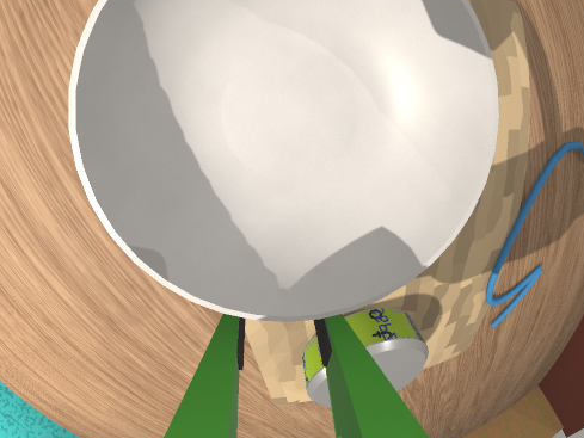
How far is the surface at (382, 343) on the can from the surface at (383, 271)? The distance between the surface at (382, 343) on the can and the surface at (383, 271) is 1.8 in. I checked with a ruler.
1.8 in.
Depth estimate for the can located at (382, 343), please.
4.2 in.
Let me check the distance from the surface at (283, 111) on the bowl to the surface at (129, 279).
3.9 in.
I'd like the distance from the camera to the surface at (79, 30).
2.3 in.
